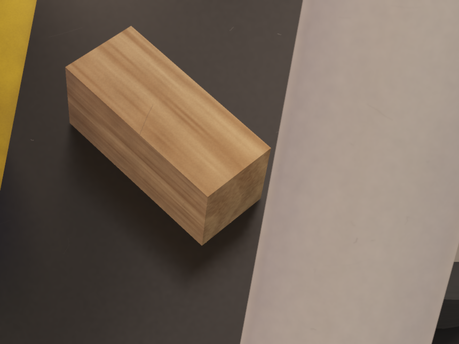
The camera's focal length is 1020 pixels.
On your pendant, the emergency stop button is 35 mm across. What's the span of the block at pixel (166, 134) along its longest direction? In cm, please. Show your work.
Depth ~ 43.0 cm
Edges: (84, 55), (248, 208)
Span in the image = sqrt((248 - 84)**2 + (208 - 55)**2) = 224 px
Actual span = depth * span in the image / focal length = 43.0 * 224 / 1020 = 9.4 cm
